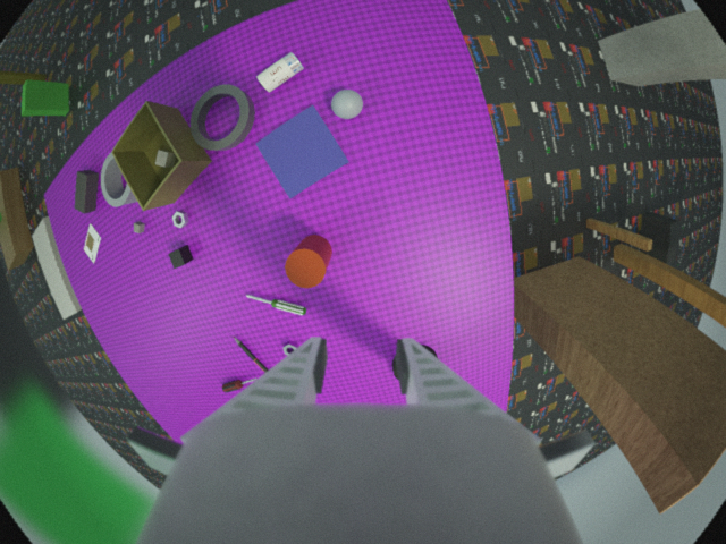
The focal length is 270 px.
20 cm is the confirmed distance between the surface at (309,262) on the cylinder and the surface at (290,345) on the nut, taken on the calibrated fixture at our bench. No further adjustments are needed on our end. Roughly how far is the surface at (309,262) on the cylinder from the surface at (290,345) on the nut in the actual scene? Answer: 20 cm
